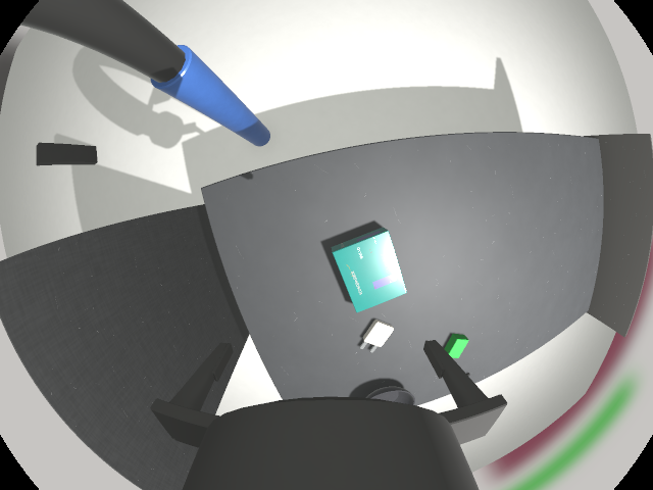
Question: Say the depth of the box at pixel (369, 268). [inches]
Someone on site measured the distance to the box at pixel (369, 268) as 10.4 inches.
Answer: That's 10.4 inches.

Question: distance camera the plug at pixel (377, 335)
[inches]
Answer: It's 11.9 inches away.

